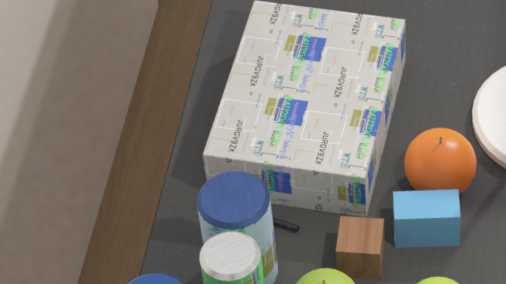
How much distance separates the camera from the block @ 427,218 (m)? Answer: 1.59
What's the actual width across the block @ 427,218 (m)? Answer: 0.06
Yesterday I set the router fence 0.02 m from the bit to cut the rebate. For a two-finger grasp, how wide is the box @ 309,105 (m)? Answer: 0.17
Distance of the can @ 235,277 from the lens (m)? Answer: 1.45
